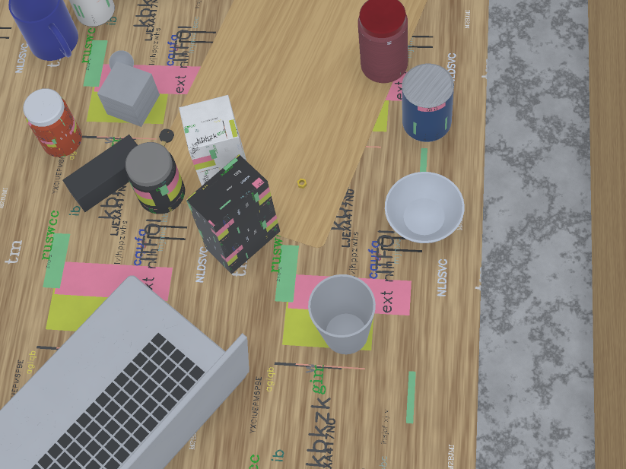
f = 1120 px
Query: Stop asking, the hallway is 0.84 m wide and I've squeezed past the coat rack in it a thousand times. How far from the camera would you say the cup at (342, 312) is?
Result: 1.59 m
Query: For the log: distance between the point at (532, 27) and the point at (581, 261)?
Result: 0.57 m
